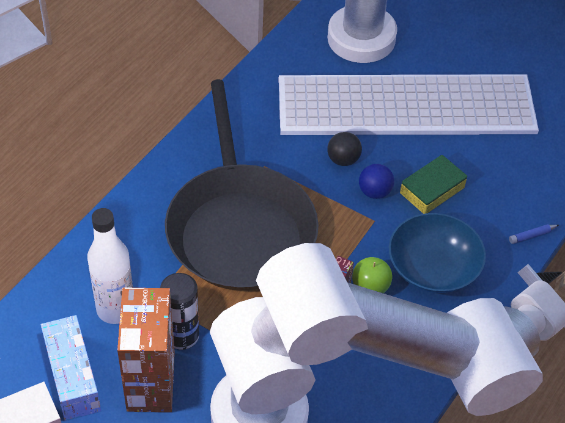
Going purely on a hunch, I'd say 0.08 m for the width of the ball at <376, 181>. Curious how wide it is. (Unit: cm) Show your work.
Depth: about 189.1 cm
Edge pixels: (364, 169), (388, 193)
Size in the image = sqrt((388 - 364)^2 + (193 - 169)^2) = 34 px
Focal length: about 1180 px
Physical size = depth * size in the image / focal length = 189.1 * 34 / 1180 = 5.4 cm
